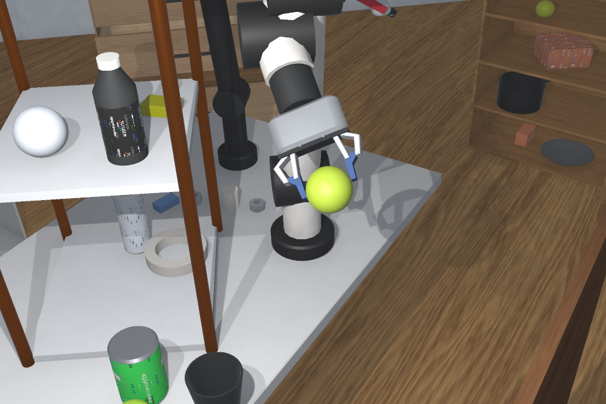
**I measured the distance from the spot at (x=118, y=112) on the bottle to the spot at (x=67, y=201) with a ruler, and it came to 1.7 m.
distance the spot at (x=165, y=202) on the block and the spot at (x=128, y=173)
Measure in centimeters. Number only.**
47.8

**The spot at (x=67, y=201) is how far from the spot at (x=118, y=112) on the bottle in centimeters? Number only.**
170

